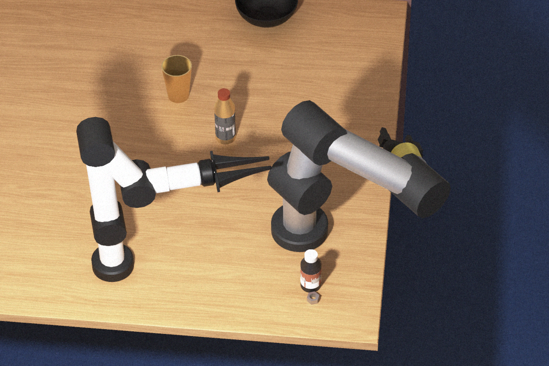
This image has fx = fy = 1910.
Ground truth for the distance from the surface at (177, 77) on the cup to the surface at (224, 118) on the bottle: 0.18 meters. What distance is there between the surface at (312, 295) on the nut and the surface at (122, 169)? Approx. 0.55 meters.
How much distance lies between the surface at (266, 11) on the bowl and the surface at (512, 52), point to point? Approx. 1.1 meters.
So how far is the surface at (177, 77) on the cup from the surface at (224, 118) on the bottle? 0.18 meters.
